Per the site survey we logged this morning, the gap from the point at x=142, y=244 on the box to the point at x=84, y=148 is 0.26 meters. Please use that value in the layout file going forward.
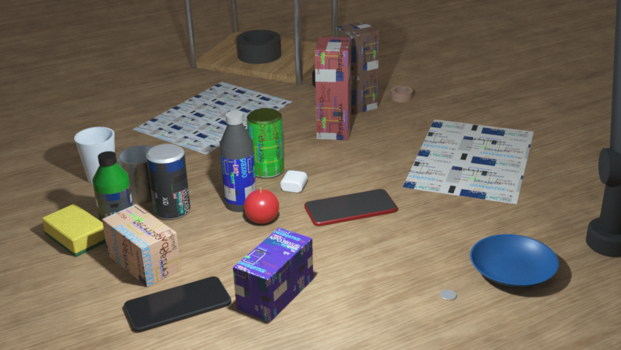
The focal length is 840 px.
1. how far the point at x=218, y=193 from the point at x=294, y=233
Roughly 0.23 meters.
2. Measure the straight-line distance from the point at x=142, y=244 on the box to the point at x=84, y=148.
0.26 meters.
